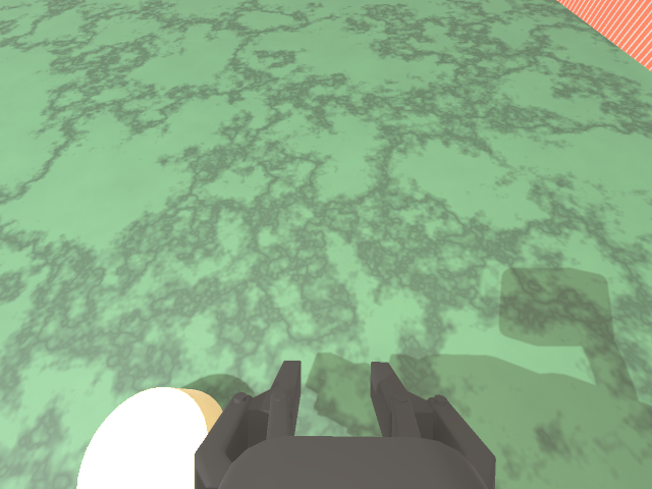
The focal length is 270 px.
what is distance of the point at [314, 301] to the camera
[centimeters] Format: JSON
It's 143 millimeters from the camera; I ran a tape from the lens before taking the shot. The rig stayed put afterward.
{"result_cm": 14.3}
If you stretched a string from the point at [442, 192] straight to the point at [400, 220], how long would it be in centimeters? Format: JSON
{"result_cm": 3.8}
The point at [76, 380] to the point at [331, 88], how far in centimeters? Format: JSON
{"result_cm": 26.7}
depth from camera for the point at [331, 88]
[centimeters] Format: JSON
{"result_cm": 24.3}
